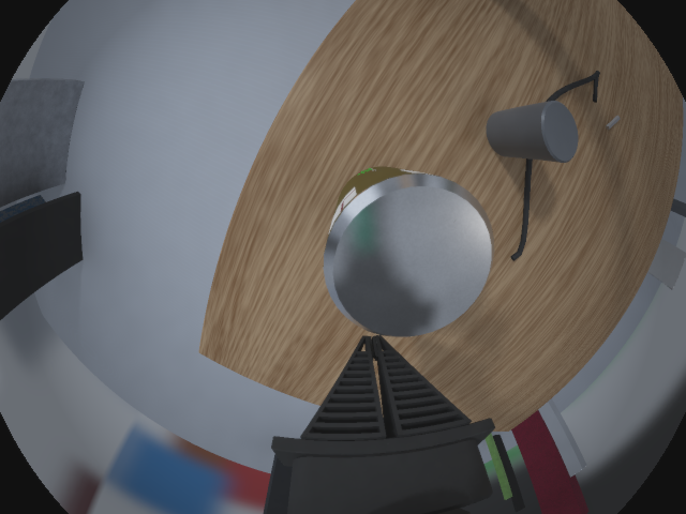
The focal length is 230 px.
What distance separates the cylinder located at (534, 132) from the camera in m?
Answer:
0.098 m
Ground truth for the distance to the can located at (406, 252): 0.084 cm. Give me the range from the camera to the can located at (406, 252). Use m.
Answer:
About 0.084 m, going by the photo. Is 0.084 cm a typo?
